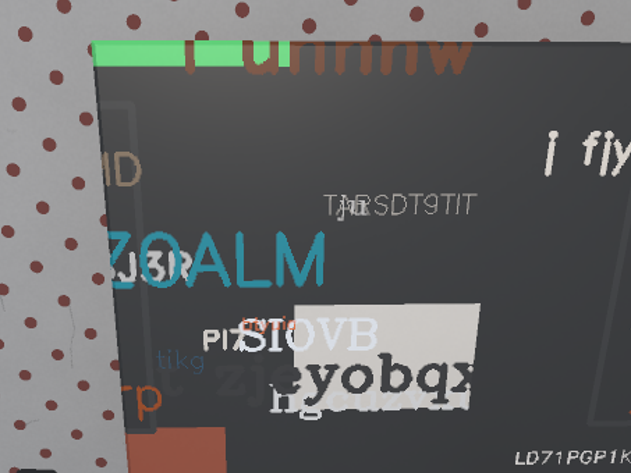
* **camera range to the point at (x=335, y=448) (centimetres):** 11.2
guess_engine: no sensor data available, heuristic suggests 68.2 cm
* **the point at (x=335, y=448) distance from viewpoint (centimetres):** 11.2
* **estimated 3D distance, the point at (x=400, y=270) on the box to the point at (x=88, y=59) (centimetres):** 7.6
